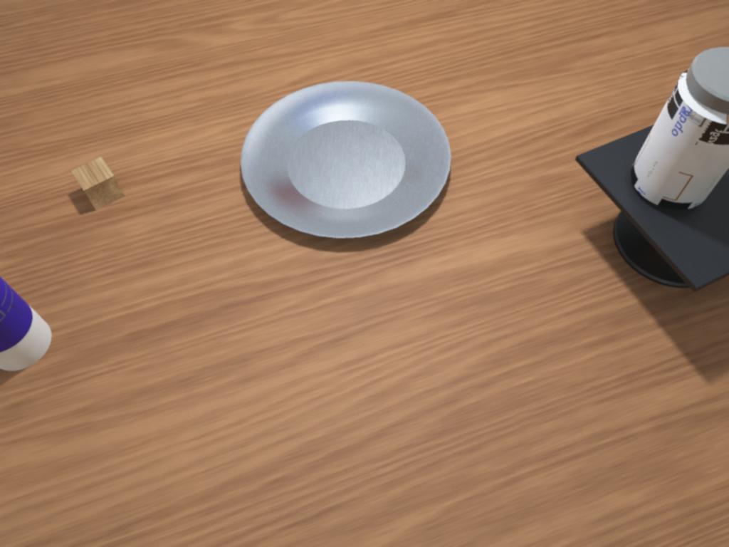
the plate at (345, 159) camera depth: 72.7 centimeters
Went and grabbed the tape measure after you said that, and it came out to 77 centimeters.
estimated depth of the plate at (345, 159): 77 centimeters
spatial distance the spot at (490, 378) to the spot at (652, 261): 24 centimeters
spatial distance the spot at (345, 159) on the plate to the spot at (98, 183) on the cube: 29.8 centimeters
